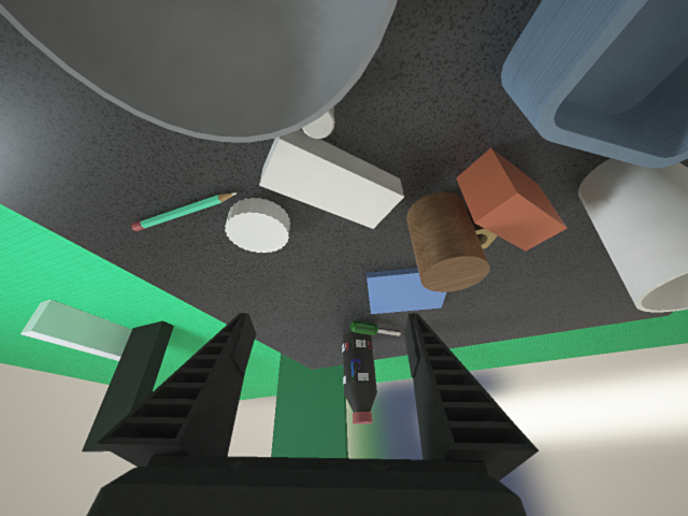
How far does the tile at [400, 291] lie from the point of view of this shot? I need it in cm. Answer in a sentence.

Seen from the camera, the tile at [400, 291] lies at a depth of 36.6 centimetres.

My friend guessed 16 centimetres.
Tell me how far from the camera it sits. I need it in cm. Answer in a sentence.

The camera is separated from the tile at [400, 291] by 36.6 centimetres.

